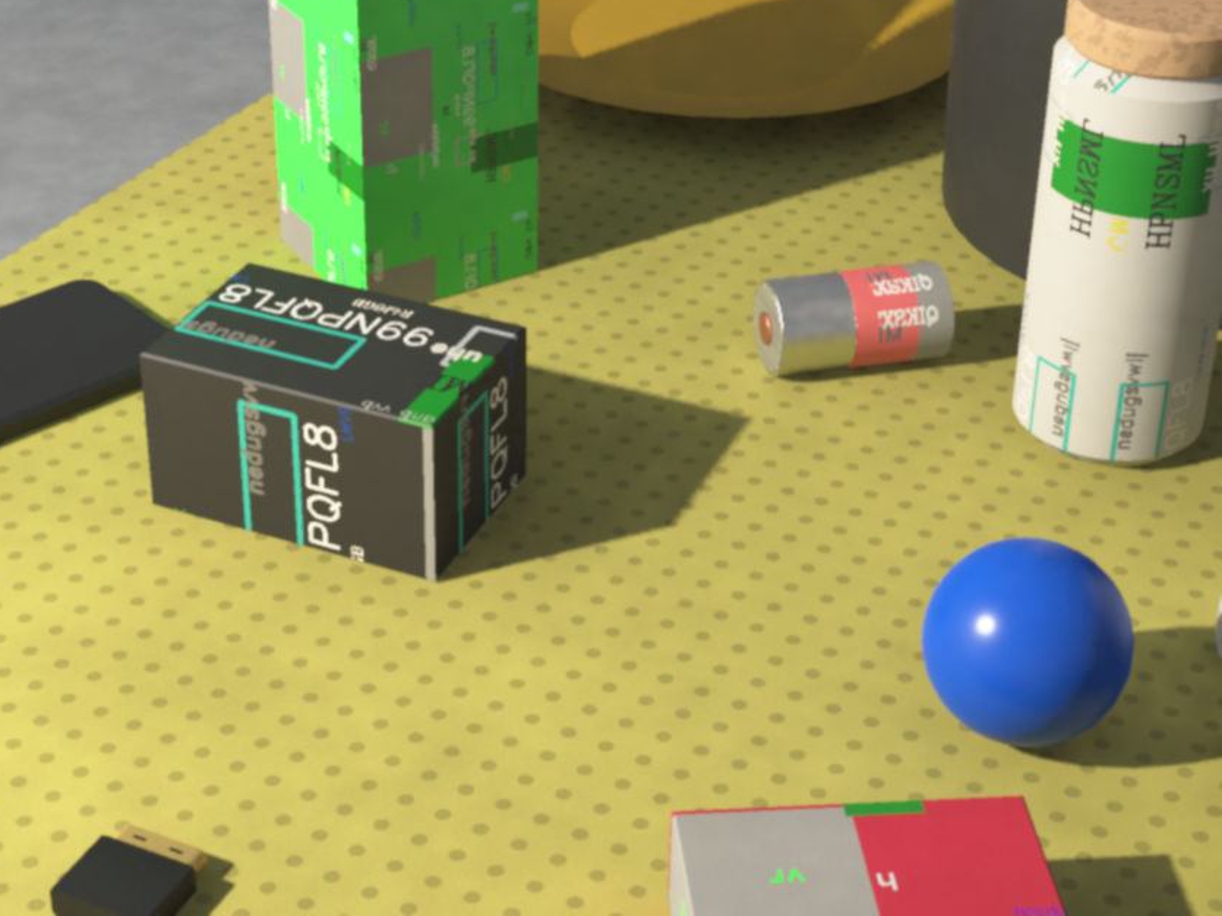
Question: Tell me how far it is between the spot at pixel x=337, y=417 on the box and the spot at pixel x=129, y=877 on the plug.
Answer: 6.5 inches

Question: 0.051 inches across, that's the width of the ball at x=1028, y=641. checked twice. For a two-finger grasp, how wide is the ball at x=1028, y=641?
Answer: About 2.2 inches, going by the photo. Is 0.051 inches a typo?

